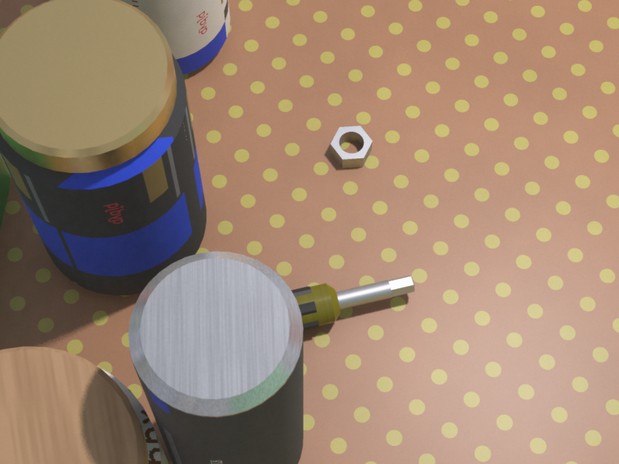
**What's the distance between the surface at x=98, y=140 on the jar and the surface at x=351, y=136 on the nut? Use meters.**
0.164 m

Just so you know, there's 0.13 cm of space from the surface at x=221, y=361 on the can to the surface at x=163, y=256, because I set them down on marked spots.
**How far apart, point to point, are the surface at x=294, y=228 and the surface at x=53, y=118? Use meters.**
0.149 m

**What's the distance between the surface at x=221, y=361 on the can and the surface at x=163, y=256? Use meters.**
About 0.132 m, going by the photo. Is 0.13 cm a typo?

